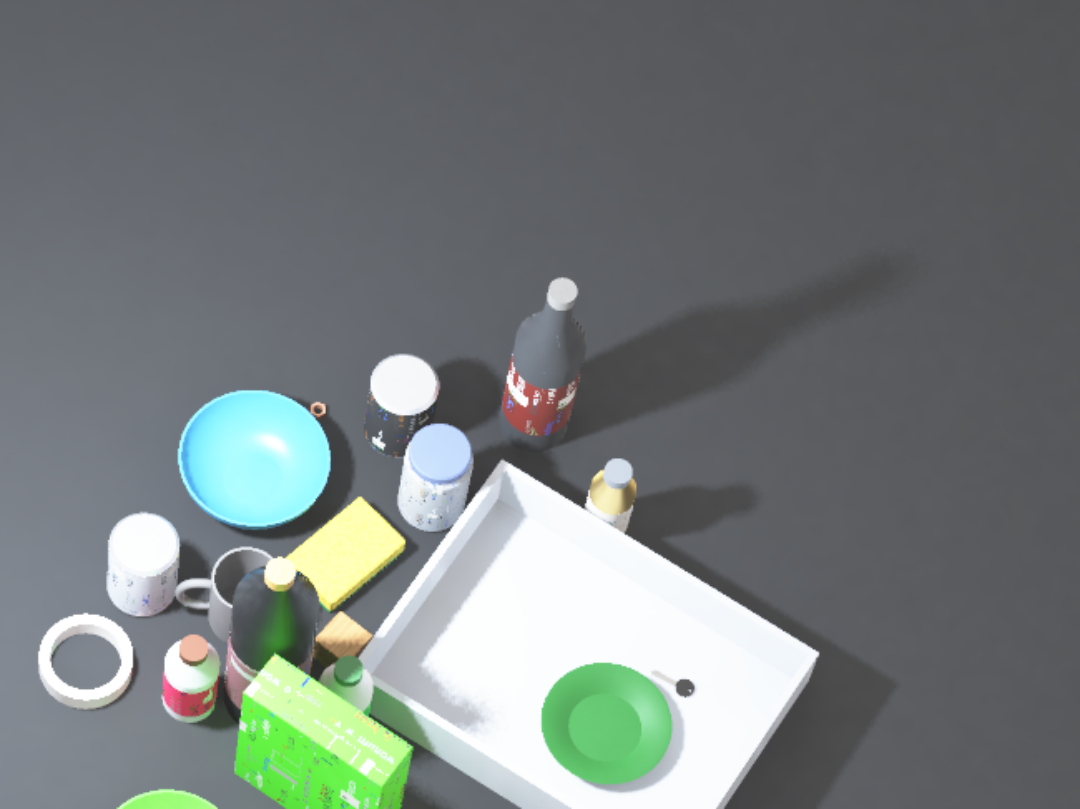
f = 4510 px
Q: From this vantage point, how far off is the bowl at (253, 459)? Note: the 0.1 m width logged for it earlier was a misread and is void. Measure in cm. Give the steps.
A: Physical size ≈ 16.2 cm
Edge pixels: (178, 460), (329, 460)
Apparent size = 329 - 178 = 151 px
Distance = focal length × physical size / apparent size = 4510 × 16.2 / 151 = 483.9 cm
